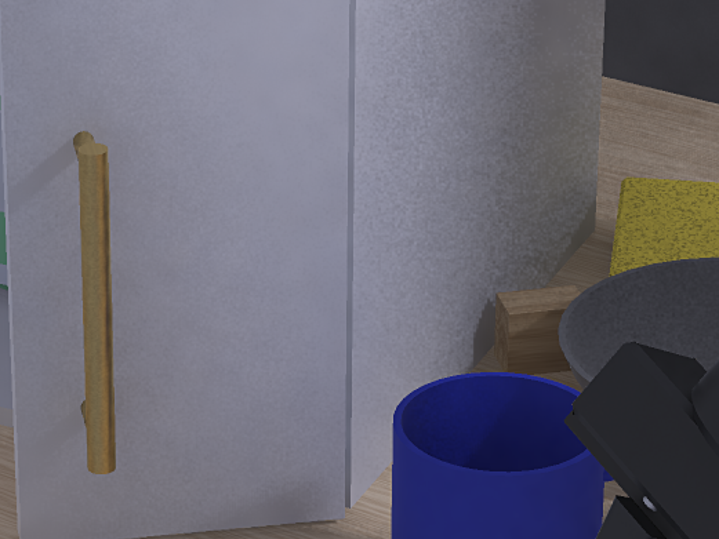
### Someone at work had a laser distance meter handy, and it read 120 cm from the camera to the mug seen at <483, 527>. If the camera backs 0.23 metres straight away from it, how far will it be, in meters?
1.43 metres.

